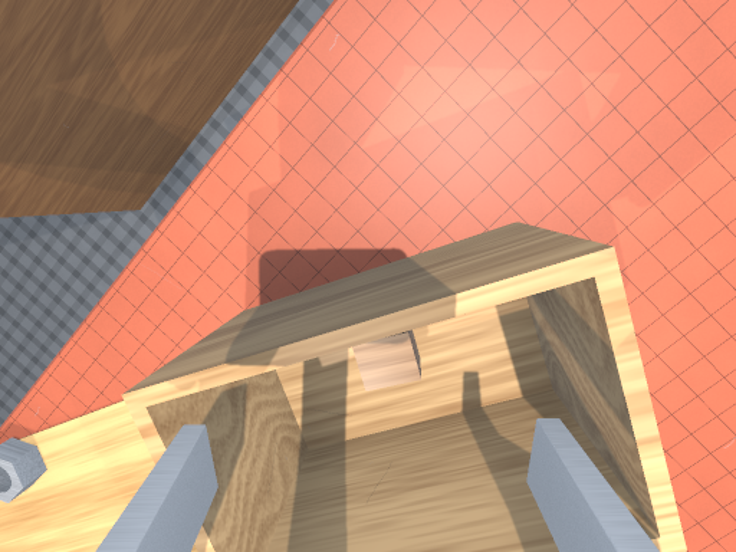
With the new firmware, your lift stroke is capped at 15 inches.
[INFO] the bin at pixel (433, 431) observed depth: 6.5 inches
